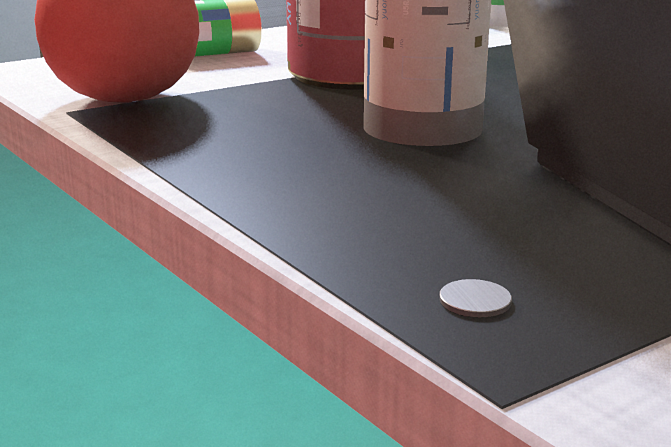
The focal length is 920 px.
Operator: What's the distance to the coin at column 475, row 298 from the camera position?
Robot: The depth is 25.7 centimetres.
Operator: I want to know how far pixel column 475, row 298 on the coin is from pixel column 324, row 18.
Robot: That's roughly 25 centimetres.
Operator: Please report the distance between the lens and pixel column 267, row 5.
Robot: Somewhere near 234.1 centimetres.
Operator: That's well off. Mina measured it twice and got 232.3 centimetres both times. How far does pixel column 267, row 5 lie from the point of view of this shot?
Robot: 232.3 centimetres from the camera.
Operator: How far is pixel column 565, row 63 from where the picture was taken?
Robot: The camera is 31.4 centimetres from pixel column 565, row 63.
